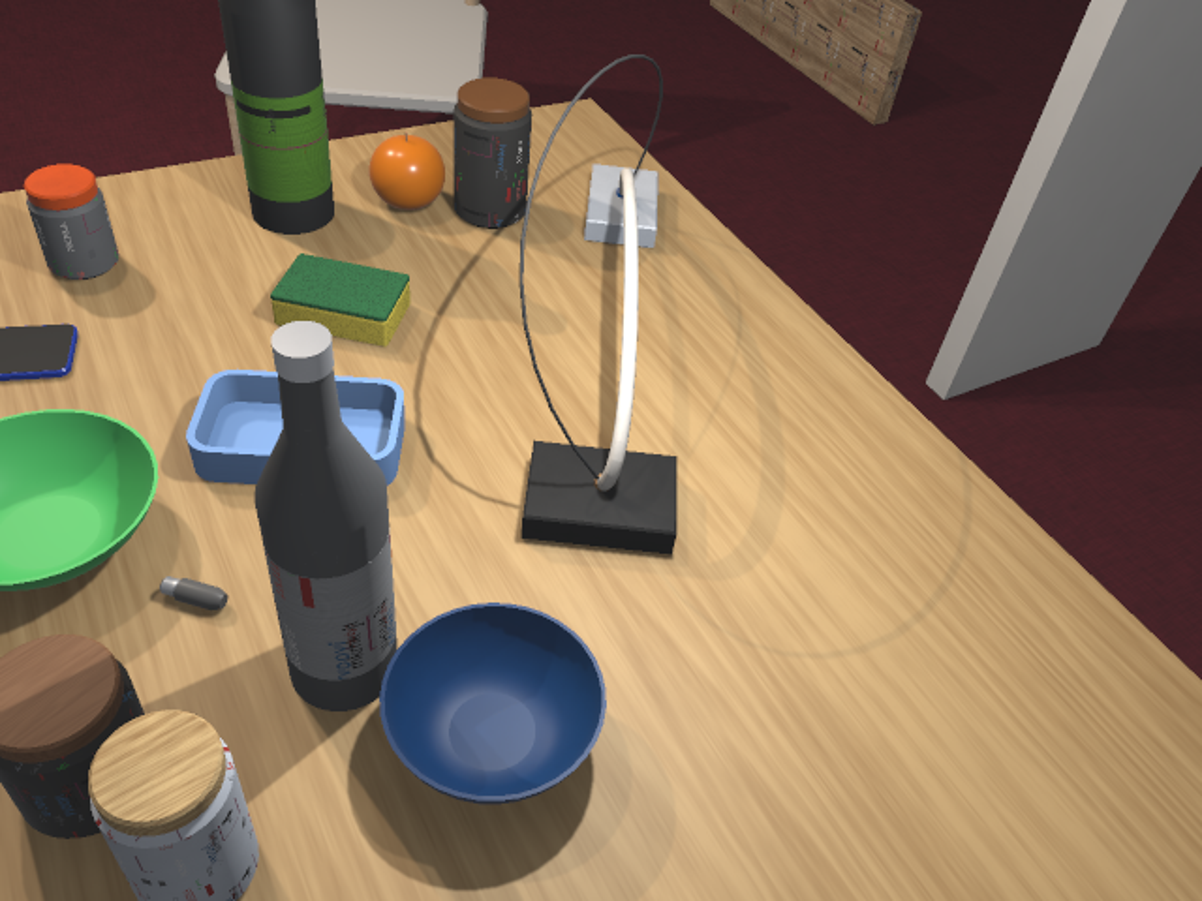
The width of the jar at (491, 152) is 8 cm.
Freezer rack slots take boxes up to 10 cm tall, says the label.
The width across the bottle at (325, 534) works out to 7 cm.
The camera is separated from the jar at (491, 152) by 108 cm.
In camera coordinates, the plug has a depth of 75 cm.
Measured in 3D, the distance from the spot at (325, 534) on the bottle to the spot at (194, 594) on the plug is 23 cm.
